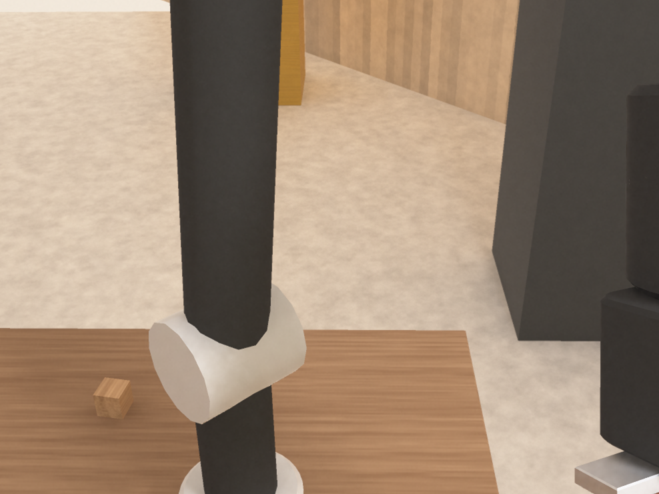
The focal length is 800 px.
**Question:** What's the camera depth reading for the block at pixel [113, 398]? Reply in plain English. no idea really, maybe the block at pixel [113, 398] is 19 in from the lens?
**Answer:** The depth is 26.2 in.

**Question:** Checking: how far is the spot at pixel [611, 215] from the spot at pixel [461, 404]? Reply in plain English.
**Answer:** Roughly 51.6 in.

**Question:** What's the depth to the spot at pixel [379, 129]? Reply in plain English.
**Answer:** 127.9 in, roughly.

